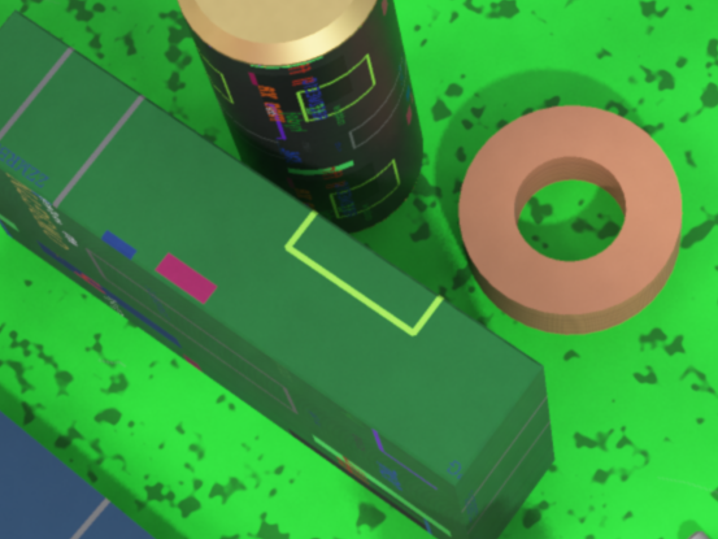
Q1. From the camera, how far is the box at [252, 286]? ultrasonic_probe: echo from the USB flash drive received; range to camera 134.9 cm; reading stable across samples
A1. ~64.9 cm.

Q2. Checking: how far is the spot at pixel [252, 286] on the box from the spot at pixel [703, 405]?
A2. ~14.9 cm.

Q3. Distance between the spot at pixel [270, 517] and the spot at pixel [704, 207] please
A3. ~15.5 cm.

